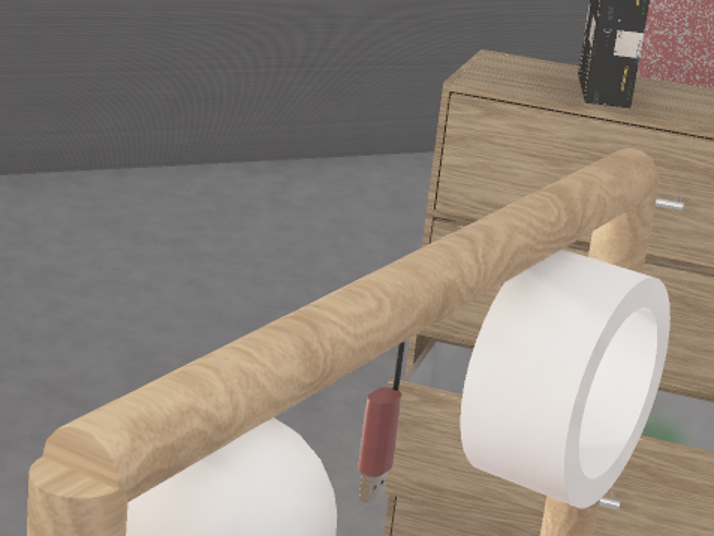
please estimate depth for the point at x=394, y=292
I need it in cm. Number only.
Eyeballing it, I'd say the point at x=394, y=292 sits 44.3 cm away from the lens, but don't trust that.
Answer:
54.5
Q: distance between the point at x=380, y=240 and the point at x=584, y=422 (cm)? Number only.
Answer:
315.2
